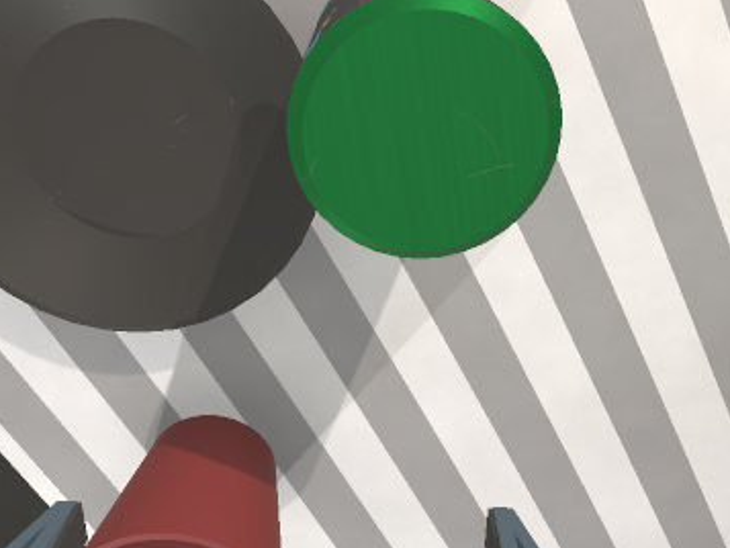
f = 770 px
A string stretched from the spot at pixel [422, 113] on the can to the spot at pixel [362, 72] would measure 17 mm.
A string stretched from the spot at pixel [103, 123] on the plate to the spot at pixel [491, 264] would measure 168 mm.
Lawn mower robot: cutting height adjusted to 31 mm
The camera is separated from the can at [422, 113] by 177 mm.
